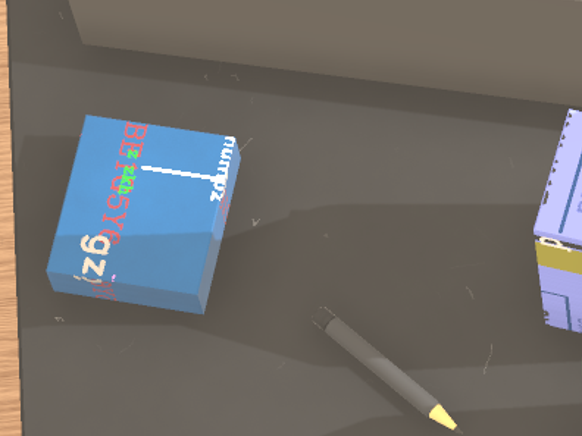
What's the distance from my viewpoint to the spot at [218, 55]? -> 7.2 ft
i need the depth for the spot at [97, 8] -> 7.1 ft
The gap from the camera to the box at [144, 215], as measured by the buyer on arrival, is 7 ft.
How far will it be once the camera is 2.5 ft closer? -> 4.5 ft
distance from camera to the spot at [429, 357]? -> 6.9 ft
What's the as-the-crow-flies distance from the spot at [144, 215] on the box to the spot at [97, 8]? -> 0.4 ft
